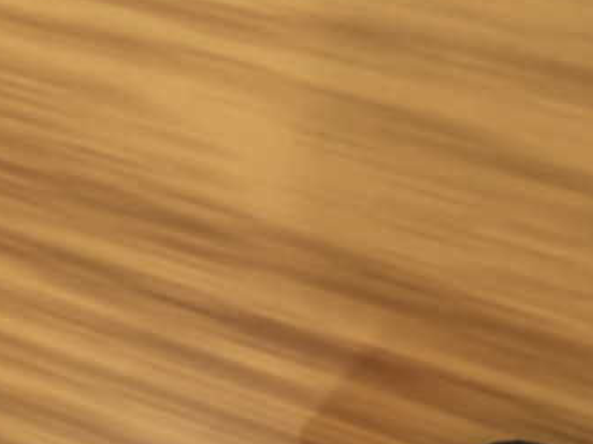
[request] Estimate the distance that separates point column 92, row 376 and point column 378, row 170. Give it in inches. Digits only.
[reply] 2.4
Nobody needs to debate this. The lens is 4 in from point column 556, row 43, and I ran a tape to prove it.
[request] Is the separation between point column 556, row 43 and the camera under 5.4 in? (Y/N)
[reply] Y
